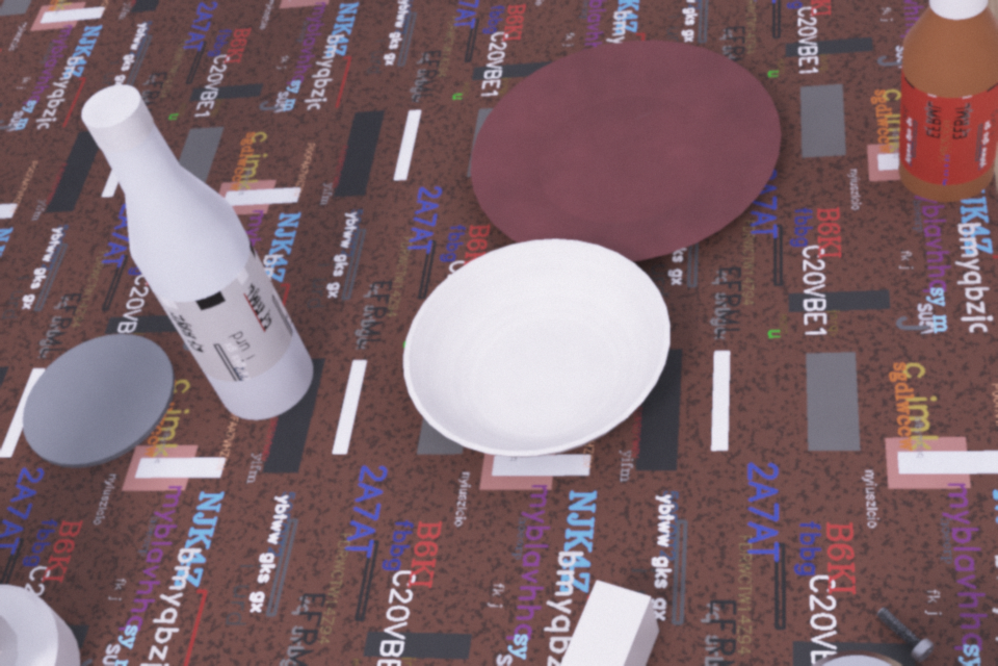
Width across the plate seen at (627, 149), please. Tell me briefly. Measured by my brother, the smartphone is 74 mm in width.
The width of the plate seen at (627, 149) is 201 mm.
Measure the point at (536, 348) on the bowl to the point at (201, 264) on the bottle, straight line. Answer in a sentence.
The 3D distance between the point at (536, 348) on the bowl and the point at (201, 264) on the bottle comes to 207 mm.
